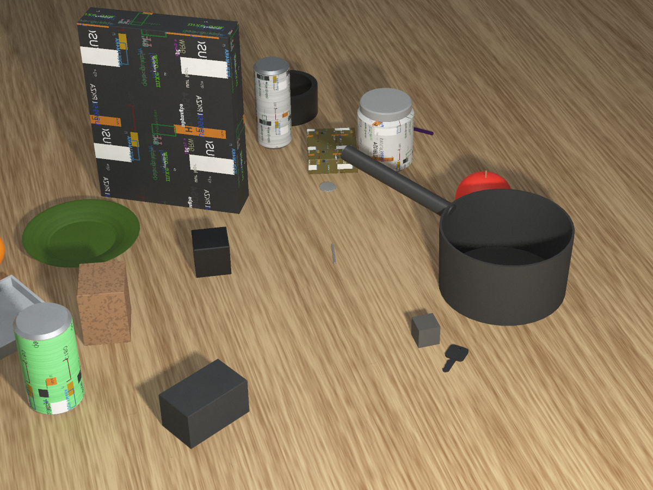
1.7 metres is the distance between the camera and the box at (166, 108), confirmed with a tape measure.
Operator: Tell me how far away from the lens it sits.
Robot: 1.7 metres
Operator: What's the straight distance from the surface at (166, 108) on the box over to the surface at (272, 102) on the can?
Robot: 0.21 metres
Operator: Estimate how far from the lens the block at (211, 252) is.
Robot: 1.64 metres
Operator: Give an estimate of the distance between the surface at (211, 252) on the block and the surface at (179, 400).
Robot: 0.28 metres
